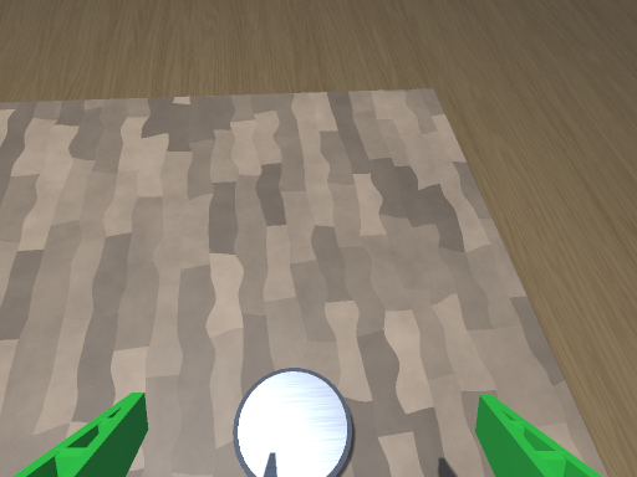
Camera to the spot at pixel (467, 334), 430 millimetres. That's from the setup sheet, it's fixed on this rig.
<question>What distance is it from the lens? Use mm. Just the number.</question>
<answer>430</answer>
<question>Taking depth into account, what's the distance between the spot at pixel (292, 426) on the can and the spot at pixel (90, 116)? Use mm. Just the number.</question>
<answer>494</answer>
